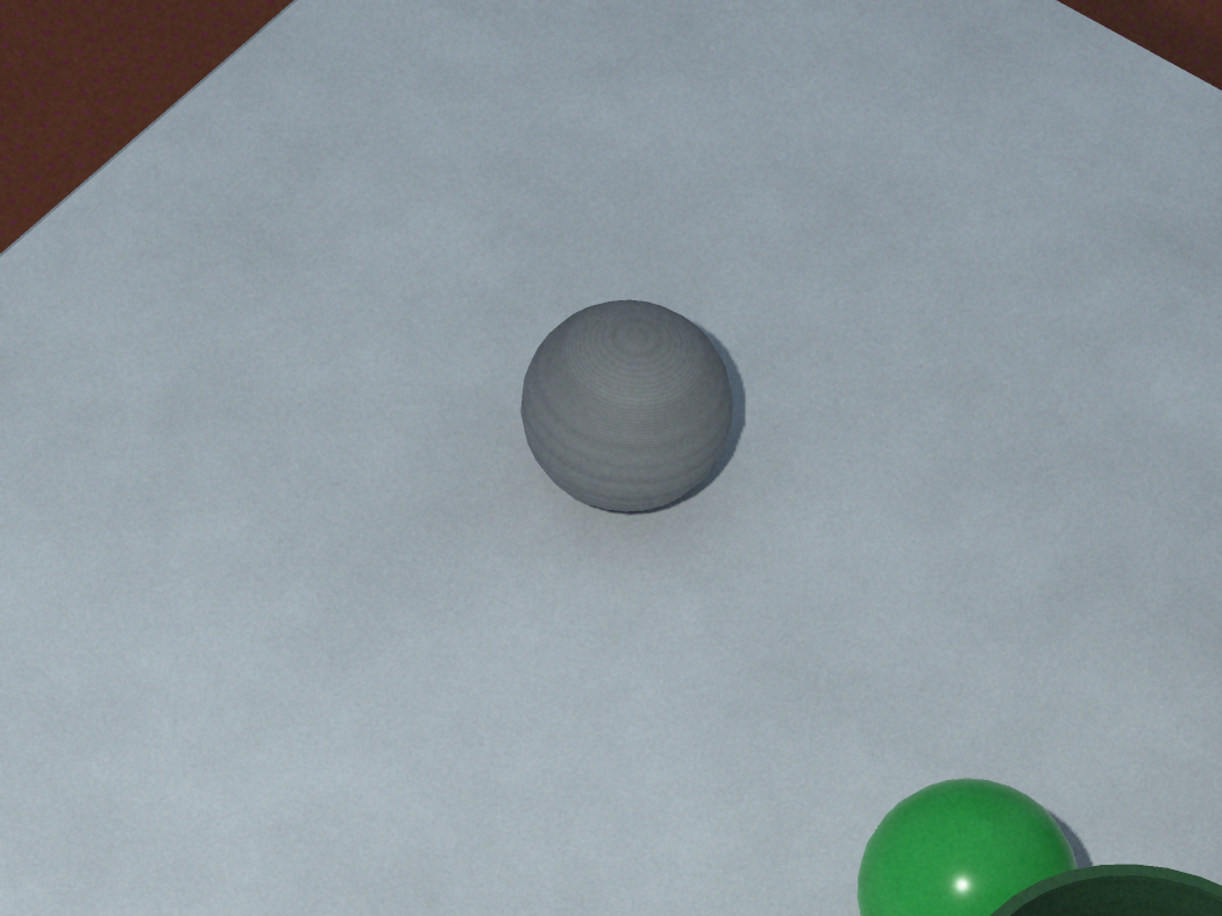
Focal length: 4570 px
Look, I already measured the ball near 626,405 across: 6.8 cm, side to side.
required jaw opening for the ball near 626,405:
6.8 cm
